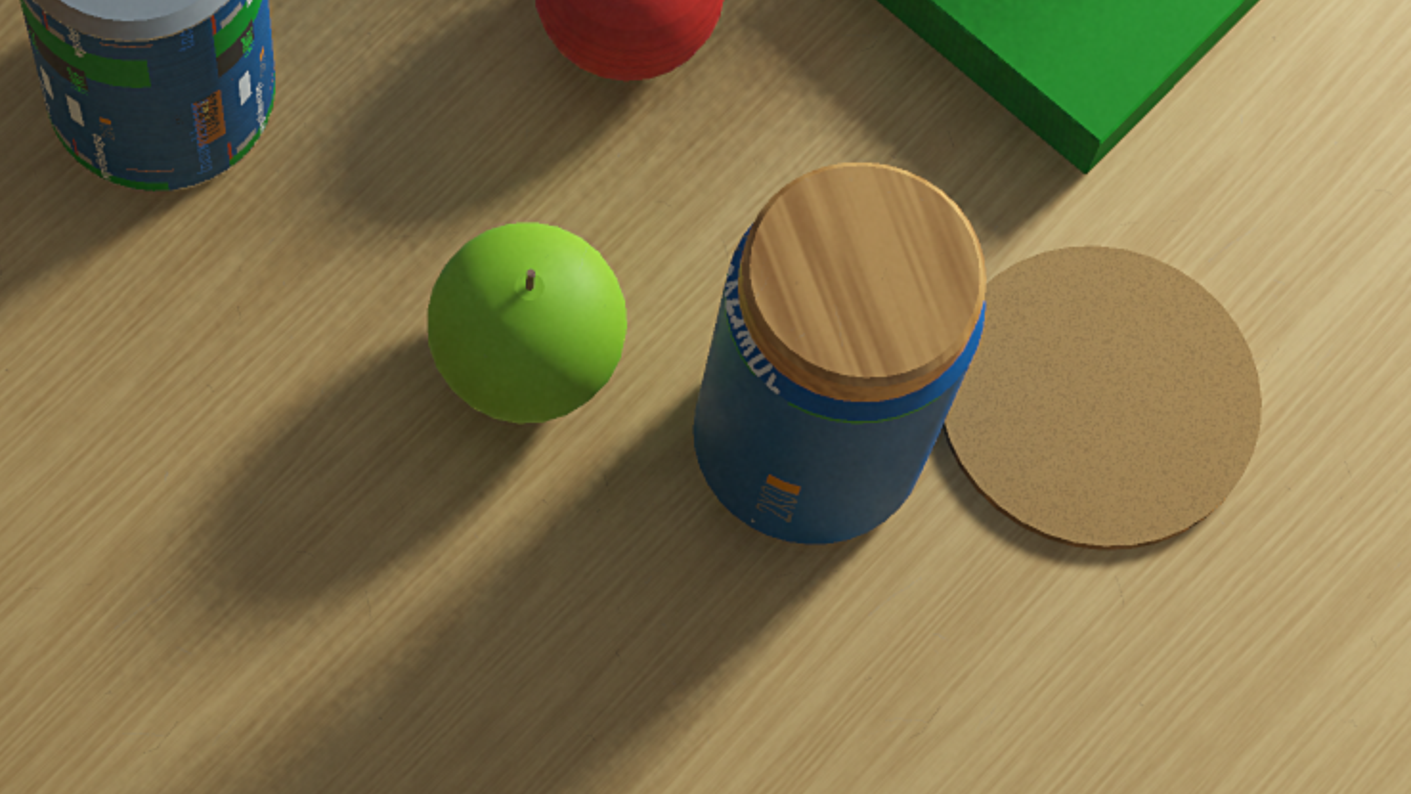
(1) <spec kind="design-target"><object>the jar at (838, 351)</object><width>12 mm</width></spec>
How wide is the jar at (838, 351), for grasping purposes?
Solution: About 69 mm.
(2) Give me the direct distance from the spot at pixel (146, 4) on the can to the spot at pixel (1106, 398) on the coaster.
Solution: About 320 mm.
